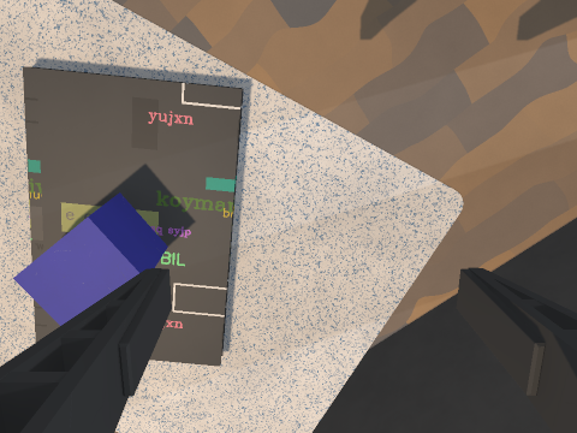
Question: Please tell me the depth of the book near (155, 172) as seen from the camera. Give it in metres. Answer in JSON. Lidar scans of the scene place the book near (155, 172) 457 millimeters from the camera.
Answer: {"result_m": 0.457}

